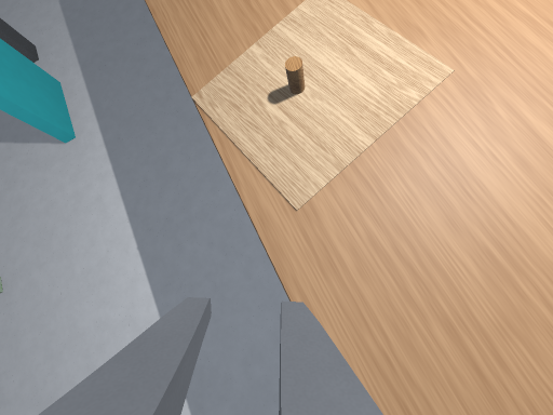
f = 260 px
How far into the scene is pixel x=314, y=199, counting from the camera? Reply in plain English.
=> About 376 mm.
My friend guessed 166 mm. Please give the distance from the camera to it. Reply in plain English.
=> 376 mm or so.
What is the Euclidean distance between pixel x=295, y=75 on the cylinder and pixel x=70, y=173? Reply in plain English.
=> 1557 mm or so.
